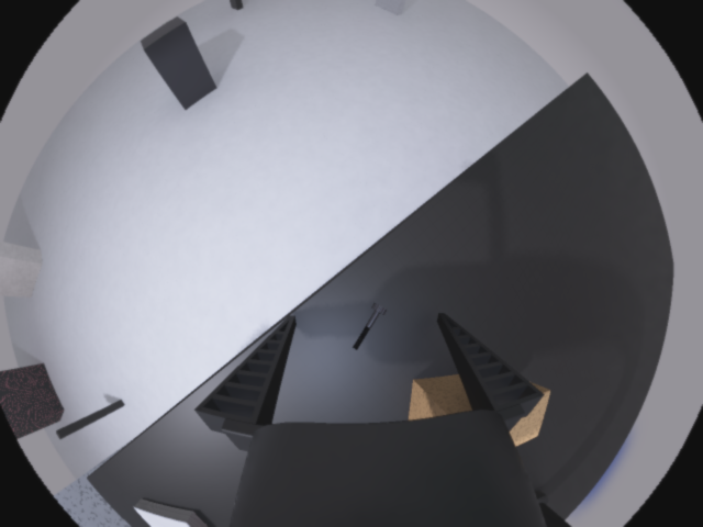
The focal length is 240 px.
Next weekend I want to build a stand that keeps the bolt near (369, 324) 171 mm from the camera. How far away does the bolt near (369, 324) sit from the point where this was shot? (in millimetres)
143 mm from the camera.
